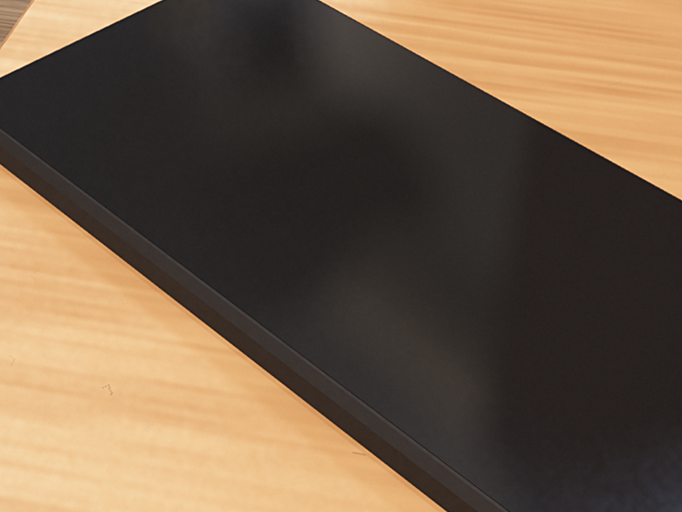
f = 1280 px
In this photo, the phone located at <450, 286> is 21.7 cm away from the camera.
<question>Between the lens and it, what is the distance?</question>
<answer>It's 21.7 cm away.</answer>
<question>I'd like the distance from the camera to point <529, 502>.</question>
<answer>That's 18.5 cm.</answer>
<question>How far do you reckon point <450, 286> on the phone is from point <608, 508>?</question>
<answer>4.9 cm</answer>
